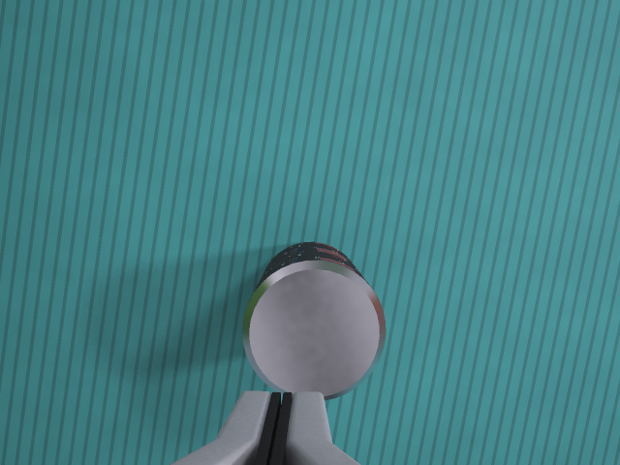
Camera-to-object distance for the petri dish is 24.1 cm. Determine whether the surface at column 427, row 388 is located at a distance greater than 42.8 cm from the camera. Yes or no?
no
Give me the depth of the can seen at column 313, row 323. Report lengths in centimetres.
24.1 cm
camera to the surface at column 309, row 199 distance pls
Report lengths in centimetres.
34.6 cm
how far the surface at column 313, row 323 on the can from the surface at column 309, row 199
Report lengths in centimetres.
12.6 cm
